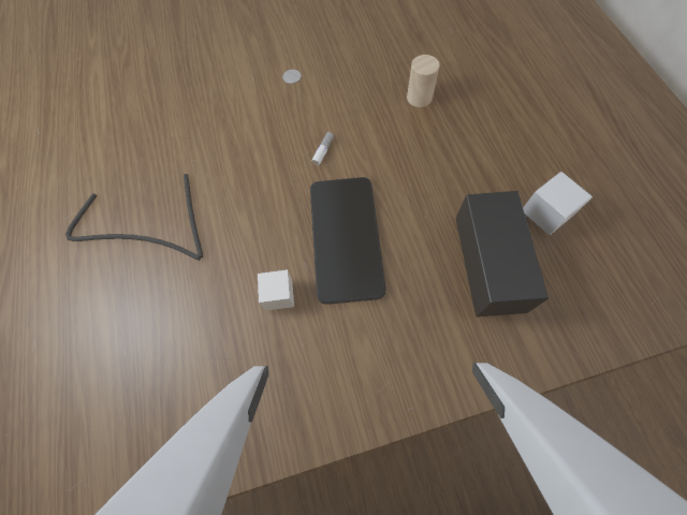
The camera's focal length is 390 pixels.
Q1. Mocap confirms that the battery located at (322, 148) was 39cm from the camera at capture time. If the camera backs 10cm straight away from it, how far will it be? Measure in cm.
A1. 49

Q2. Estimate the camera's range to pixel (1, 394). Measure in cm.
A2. 31.7

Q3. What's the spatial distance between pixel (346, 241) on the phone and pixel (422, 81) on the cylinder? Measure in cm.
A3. 17.9

